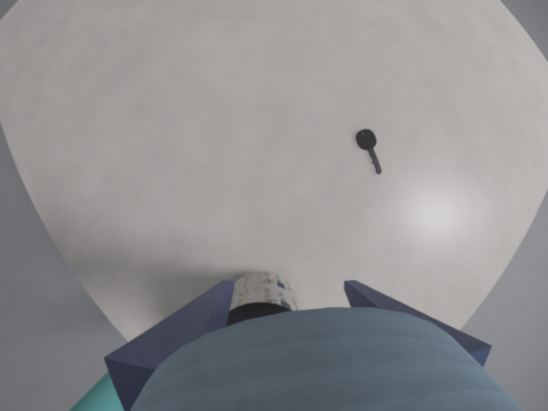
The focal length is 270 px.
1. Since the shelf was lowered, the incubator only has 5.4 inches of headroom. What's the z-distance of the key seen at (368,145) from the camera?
11 inches
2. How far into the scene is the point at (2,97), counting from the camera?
10.6 inches
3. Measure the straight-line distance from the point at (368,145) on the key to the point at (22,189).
72.3 inches
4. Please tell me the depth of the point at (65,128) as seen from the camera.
10.7 inches
